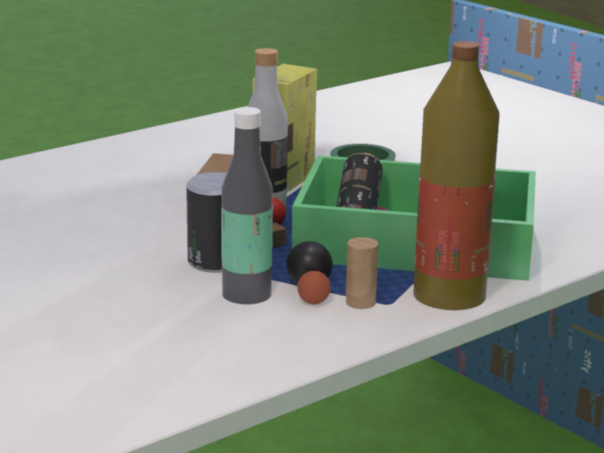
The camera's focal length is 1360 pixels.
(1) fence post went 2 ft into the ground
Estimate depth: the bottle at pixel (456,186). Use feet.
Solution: Approx. 5 ft
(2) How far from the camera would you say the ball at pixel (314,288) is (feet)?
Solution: Approx. 5 ft
